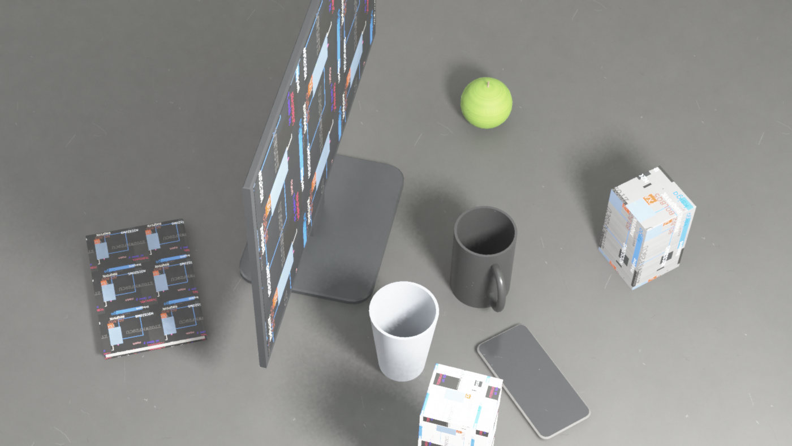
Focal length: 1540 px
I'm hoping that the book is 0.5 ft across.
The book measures 0.4 ft across.
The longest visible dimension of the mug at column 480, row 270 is 0.4 ft.
